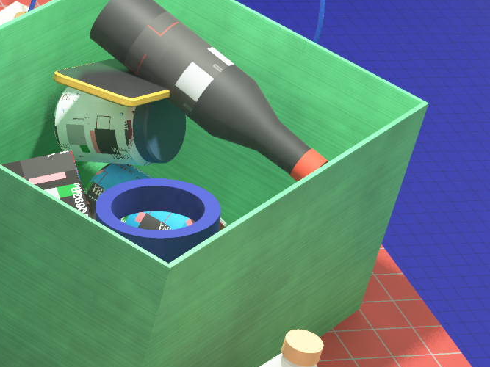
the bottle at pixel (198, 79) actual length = 0.23 metres
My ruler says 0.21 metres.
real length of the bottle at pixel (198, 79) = 0.21 metres
